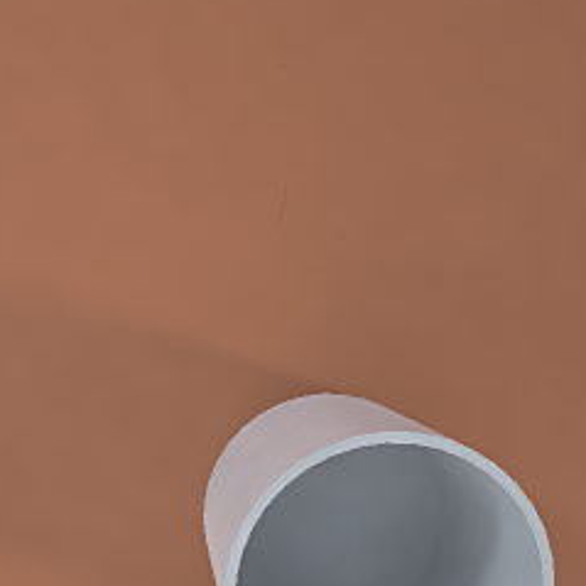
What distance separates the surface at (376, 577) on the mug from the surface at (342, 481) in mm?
Approximately 38 mm.
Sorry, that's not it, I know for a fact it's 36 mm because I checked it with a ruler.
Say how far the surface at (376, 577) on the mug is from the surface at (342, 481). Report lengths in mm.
From what you told me, 36 mm.
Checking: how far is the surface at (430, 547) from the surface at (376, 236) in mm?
Straight line: 107 mm.
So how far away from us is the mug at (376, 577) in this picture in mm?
That's 307 mm.
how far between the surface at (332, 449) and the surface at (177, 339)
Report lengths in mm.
It comes to 93 mm.
